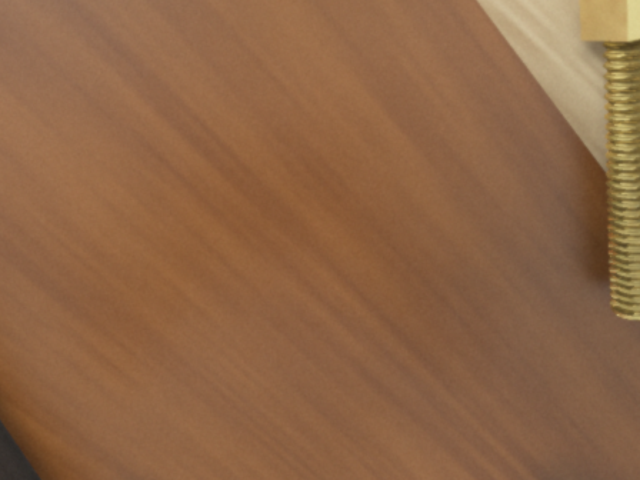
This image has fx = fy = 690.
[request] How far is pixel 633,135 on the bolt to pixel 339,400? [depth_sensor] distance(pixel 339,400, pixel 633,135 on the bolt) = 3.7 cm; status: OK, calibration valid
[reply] 3.7 cm.
